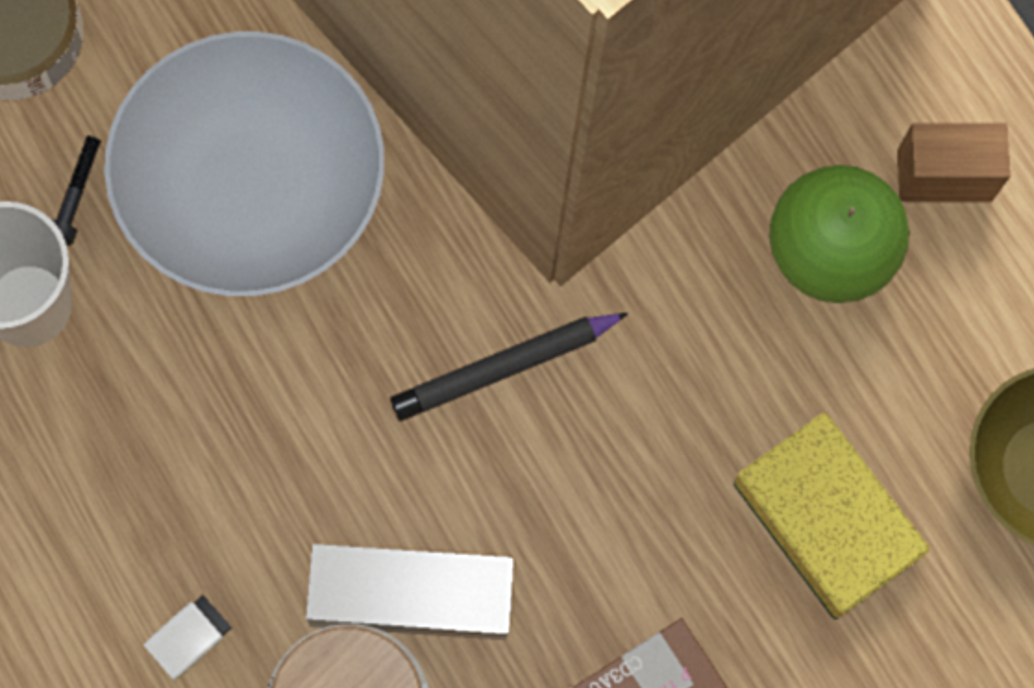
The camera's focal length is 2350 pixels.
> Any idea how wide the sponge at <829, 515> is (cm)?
7 cm
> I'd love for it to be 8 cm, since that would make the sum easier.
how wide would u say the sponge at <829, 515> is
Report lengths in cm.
7 cm
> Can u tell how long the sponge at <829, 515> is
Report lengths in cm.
10 cm
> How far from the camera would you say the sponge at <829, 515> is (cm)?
130 cm
